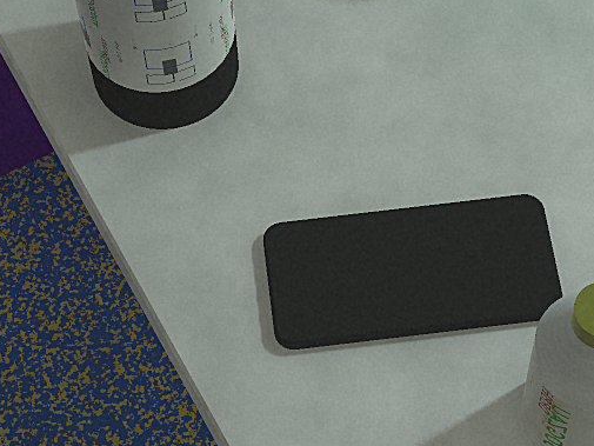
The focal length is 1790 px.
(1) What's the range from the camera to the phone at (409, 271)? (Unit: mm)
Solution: About 996 mm.
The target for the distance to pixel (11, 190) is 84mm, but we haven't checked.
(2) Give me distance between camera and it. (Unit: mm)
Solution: About 1913 mm.
